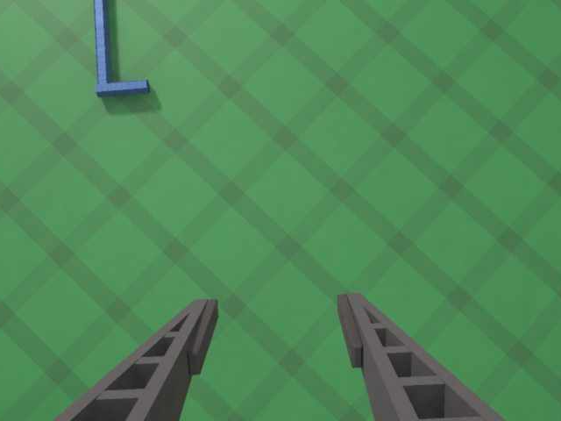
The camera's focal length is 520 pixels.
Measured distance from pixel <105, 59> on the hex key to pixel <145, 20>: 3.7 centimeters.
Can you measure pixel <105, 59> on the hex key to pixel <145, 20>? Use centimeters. 3.7
